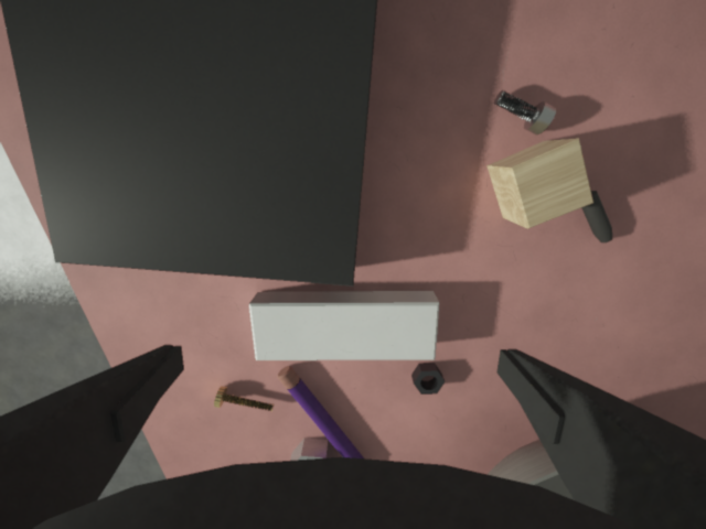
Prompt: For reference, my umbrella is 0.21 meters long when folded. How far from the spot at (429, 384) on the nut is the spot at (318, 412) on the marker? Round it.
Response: About 0.08 meters apart.

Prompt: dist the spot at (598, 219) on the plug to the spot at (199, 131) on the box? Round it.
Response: Roughly 0.22 meters.

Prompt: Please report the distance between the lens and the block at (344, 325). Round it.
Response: About 0.21 meters.

